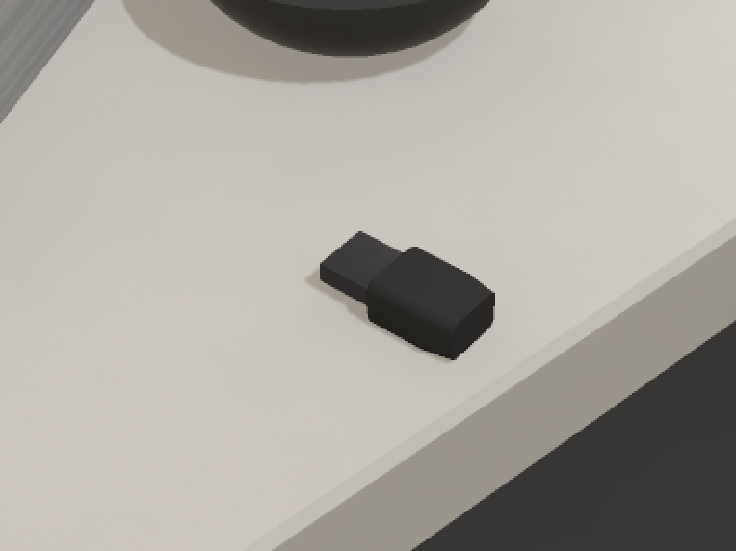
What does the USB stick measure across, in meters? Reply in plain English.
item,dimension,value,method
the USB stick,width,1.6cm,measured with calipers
It's 0.016 m, as stated.
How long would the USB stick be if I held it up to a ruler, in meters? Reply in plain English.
0.032 m end to end.
